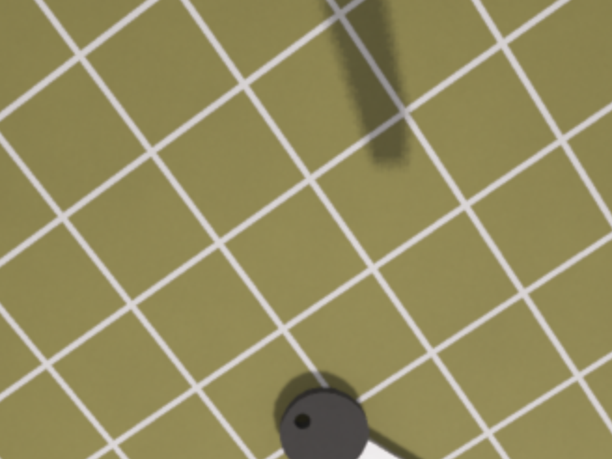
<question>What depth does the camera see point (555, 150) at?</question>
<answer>Approximately 18.1 centimetres</answer>
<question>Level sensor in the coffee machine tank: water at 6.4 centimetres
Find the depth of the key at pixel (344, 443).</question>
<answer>Approximately 18.8 centimetres</answer>
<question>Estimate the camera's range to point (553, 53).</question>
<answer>Approximately 17.7 centimetres</answer>
